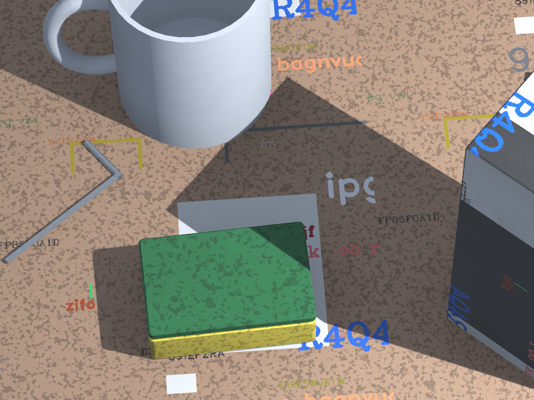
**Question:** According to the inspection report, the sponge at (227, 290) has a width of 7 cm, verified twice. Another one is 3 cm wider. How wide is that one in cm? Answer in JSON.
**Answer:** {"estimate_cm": 10}

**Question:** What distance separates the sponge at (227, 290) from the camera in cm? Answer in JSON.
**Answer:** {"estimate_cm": 110}

